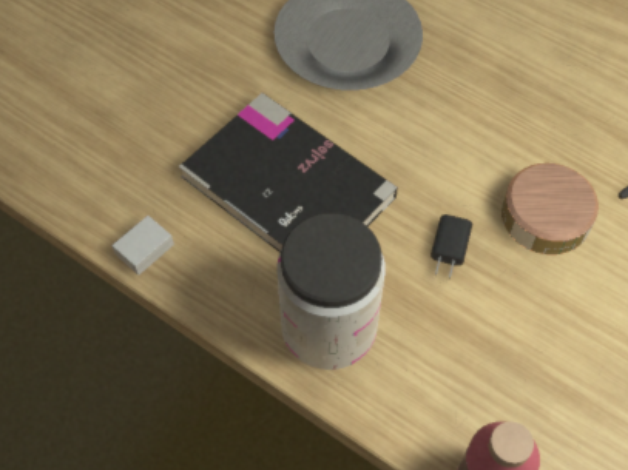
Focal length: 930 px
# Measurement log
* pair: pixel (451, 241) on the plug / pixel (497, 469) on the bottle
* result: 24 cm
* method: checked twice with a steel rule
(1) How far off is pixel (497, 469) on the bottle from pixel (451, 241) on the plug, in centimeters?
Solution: 24
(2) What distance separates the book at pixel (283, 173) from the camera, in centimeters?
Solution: 86.4
